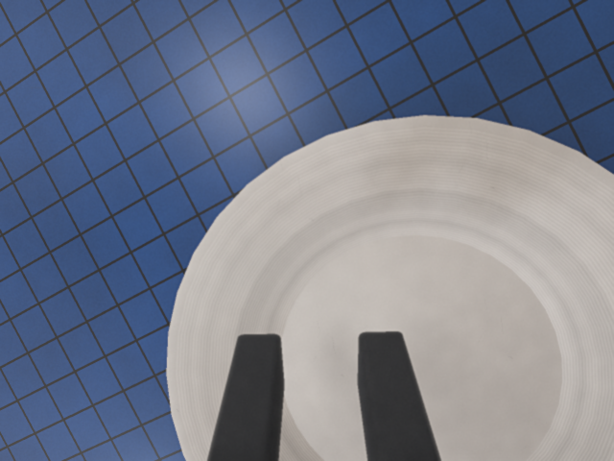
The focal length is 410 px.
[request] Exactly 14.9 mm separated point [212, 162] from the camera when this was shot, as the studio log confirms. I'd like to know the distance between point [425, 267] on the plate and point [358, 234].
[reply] 2.5cm
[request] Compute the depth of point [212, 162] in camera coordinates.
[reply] It looks closer to 14.9cm, so I'd double-check that 14.9 mm.
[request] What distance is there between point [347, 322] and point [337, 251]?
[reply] 2.6cm
